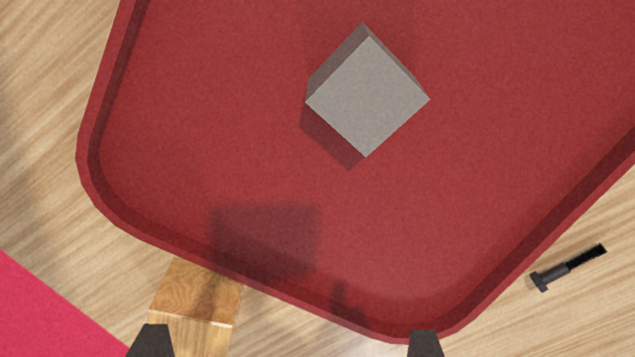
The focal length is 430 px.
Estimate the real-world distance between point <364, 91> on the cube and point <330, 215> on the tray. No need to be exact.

10cm or so.

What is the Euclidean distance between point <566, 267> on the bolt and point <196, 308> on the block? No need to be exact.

approx 23cm

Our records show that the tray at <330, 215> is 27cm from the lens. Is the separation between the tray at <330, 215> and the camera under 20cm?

No

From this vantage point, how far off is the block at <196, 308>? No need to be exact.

The depth is 26cm.

